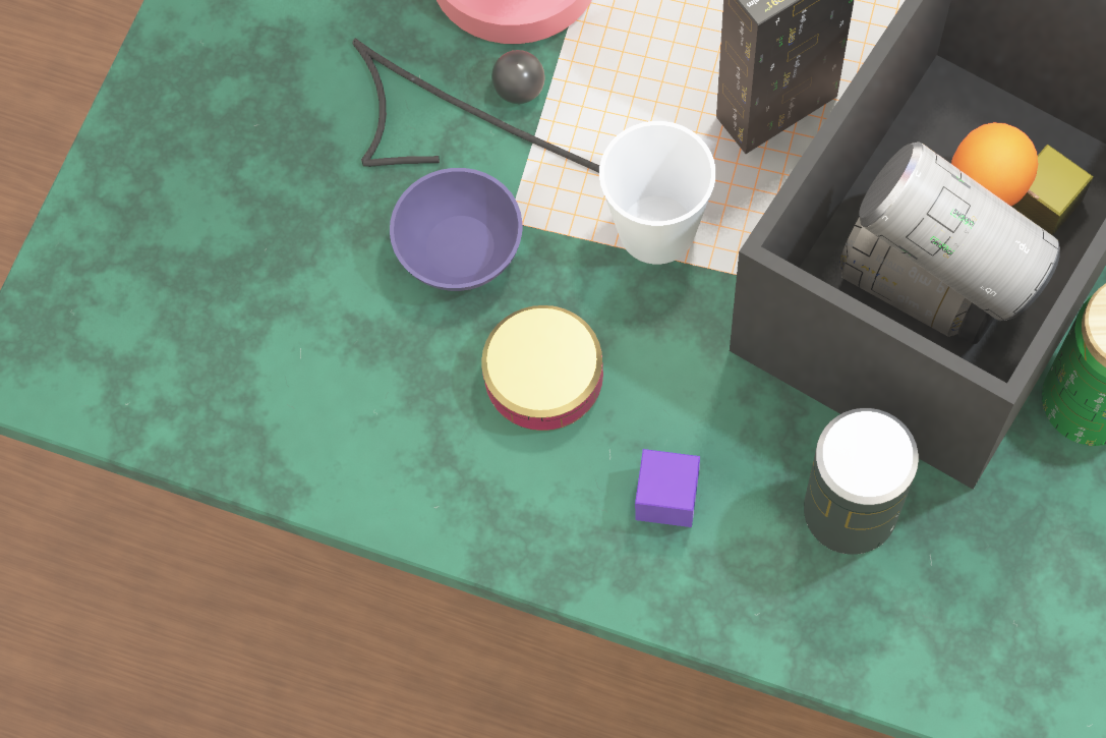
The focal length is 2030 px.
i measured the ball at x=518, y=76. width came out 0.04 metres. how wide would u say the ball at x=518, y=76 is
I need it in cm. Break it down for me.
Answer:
Actual span ≈ 4.0 cm, as given
So the width is 4.0 cm.
